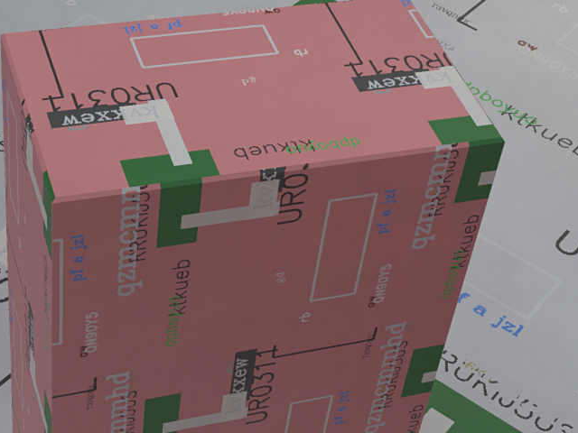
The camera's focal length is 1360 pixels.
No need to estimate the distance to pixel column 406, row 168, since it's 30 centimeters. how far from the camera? 30 centimeters.
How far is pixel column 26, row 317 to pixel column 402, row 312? About 9.3 centimeters.
